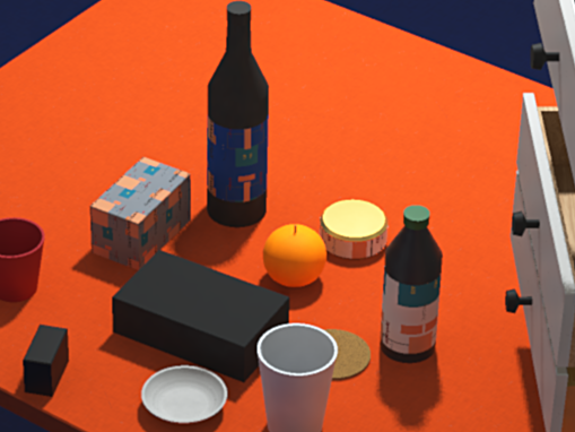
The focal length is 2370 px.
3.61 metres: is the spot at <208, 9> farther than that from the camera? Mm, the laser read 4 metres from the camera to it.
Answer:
Yes.
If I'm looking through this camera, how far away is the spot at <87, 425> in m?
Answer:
3.16
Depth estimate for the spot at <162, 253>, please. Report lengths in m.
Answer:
3.35
